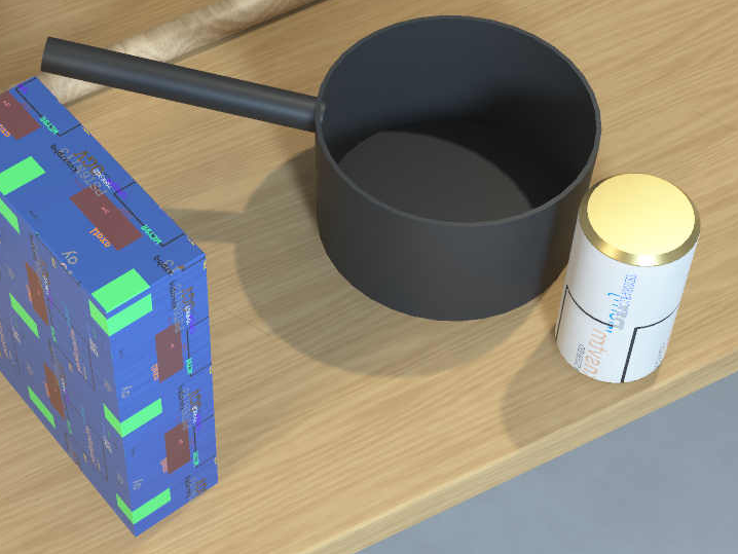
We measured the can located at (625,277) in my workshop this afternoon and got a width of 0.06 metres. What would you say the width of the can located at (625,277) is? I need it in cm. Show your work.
Actual size ≈ 6.0 cm (your figure)
Answer: 6.0 cm
